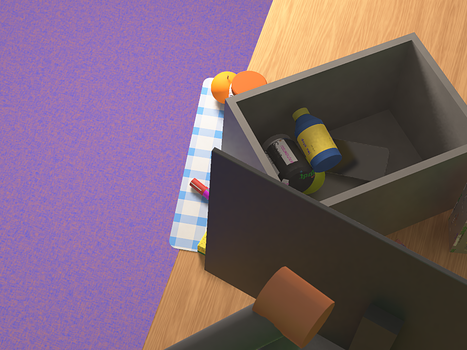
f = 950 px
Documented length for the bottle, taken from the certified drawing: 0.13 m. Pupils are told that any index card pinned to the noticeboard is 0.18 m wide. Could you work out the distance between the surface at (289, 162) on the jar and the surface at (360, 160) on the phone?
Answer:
0.2 m
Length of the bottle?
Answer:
0.13 m
